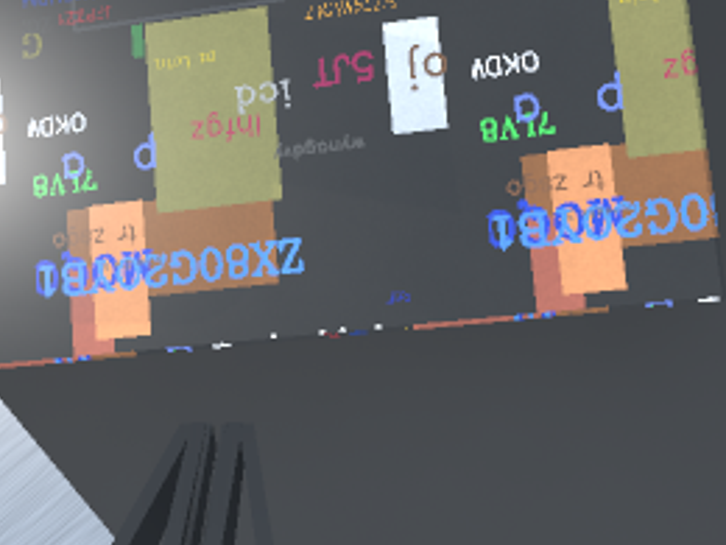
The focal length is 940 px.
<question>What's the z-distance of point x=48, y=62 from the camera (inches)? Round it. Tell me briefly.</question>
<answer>The depth is 7 inches.</answer>
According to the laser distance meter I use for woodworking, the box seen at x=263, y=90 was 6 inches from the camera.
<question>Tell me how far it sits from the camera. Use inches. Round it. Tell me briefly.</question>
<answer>I'll go with the given 6 inches.</answer>
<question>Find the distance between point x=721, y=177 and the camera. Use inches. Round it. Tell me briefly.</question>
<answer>The depth is 6 inches.</answer>
